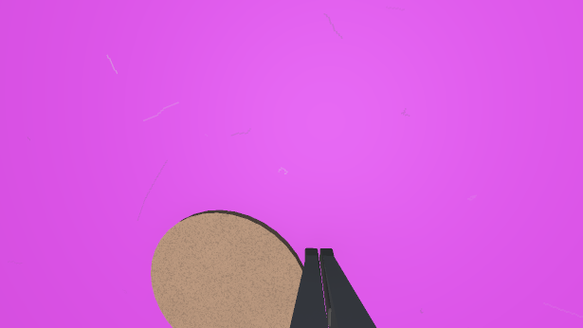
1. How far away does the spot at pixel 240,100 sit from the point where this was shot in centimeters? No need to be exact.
~13 centimetres
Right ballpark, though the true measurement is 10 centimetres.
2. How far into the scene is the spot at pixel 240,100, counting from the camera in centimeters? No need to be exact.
10 centimetres
